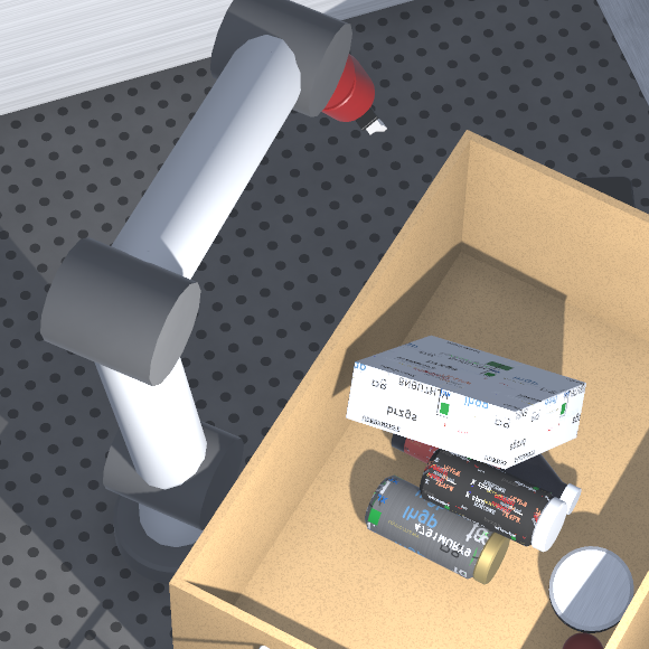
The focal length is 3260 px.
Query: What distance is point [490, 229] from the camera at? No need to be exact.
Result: The depth is 3.5m.
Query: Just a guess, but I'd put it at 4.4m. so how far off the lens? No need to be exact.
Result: I'd say 3.5m.
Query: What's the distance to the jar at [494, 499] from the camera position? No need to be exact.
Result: Maybe 3.3m.
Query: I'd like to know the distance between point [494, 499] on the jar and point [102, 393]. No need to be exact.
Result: It's about 0.5m.
